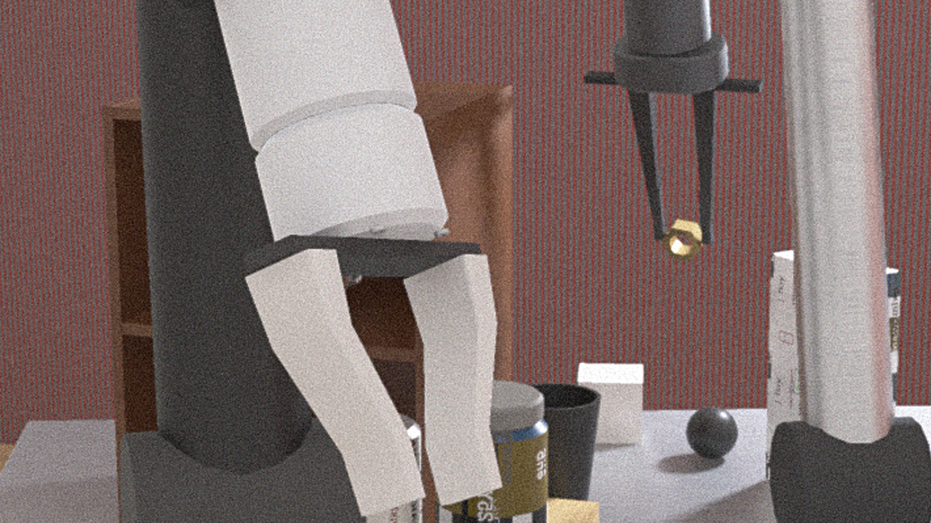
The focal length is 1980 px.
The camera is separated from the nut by 1.46 metres.
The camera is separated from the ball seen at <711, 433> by 1.5 metres.
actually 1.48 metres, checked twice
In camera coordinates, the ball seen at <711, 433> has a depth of 1.48 metres.
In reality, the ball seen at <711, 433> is 0.04 metres wide.
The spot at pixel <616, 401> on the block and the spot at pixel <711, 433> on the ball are 0.08 metres apart.
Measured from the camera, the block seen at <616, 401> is 1.53 metres away.
